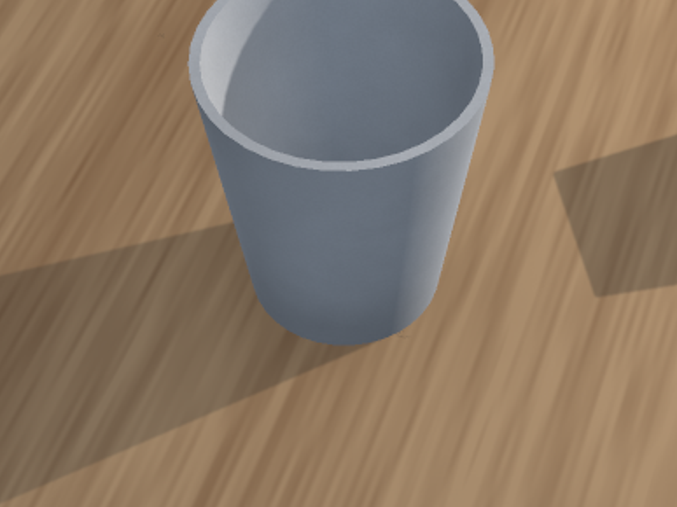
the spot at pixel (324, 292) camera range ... 51.1 cm
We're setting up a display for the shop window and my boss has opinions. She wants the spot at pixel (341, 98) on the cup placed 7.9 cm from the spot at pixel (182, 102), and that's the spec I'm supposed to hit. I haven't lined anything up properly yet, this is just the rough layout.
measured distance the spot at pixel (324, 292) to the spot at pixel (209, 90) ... 6.6 cm
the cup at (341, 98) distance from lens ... 54 cm
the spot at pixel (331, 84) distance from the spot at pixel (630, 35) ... 13 cm
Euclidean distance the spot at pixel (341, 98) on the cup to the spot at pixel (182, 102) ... 7.8 cm
